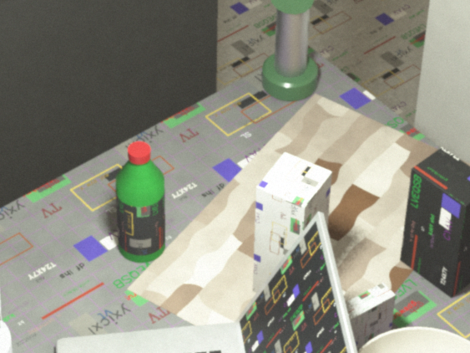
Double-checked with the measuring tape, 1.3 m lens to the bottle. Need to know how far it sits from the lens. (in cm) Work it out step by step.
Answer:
Depth = 130.0 cm (from the question)
Answer: 130.0 cm
